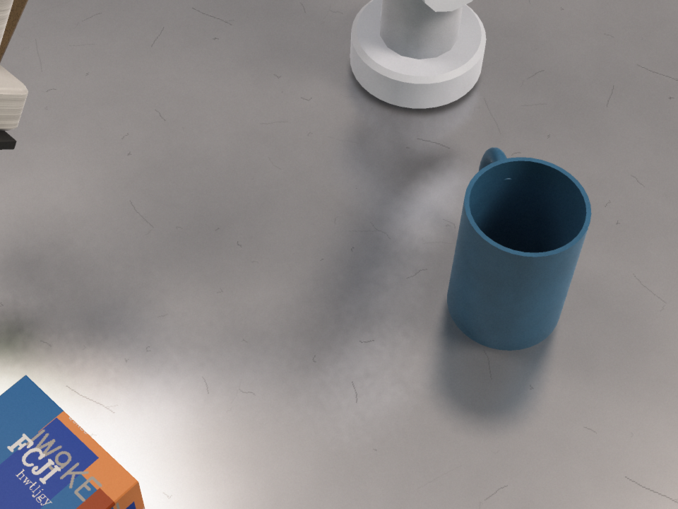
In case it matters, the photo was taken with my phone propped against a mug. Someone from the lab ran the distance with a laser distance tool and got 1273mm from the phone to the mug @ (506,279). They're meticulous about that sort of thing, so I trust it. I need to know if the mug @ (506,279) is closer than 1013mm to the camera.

No

